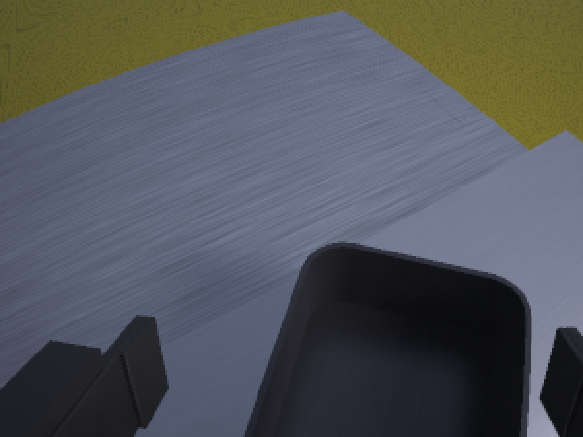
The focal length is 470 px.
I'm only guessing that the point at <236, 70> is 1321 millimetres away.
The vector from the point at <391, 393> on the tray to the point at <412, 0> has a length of 2530 millimetres.
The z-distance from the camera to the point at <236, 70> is 357 millimetres.
